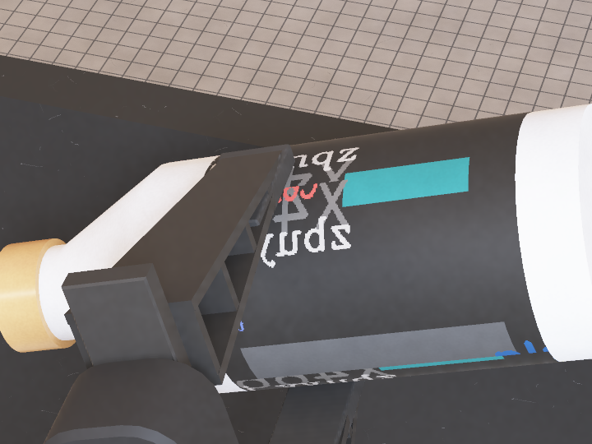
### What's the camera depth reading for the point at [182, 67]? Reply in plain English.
The depth of the point at [182, 67] is 2494 mm.

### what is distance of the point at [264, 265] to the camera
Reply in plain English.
In camera coordinates, the point at [264, 265] has a depth of 499 mm.

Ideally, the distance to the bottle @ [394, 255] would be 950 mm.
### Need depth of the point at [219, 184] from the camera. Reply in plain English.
The point at [219, 184] is at a depth of 491 mm.

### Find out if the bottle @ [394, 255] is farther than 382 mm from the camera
Yes.

